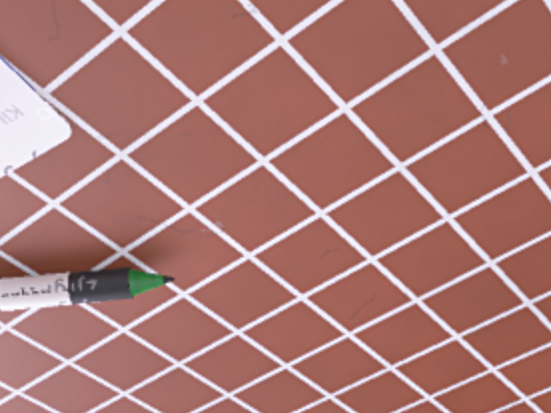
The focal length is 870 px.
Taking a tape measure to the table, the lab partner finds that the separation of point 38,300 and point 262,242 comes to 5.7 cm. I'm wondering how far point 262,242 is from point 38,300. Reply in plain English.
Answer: 5.7 cm
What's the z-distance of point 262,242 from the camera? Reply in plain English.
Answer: The camera is 21.5 cm from point 262,242.
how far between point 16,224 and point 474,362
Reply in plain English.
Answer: Straight line: 13.8 cm.
